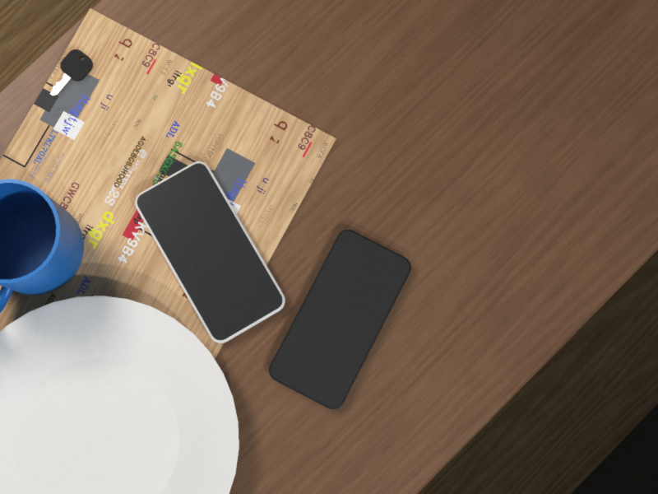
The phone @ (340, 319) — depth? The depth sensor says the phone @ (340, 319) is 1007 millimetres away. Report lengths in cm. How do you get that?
Depth = 100.7 cm (from the question)
No estimate is needed, so the answer is 100.7 cm.
